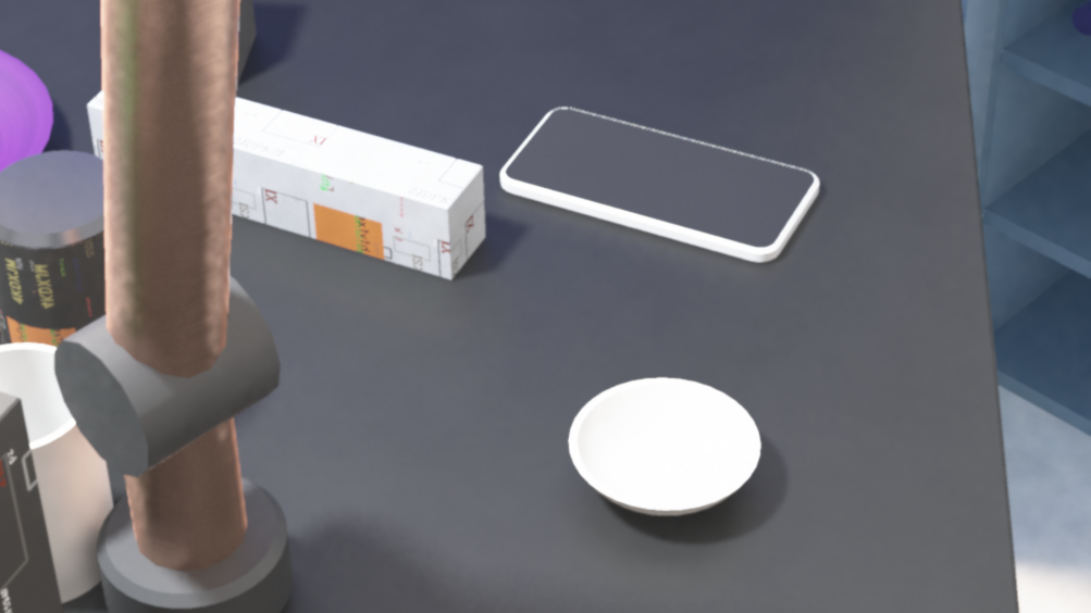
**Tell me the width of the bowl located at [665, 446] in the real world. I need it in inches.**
~3.1 inches

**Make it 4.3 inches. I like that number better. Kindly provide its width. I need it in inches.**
~3.1 inches

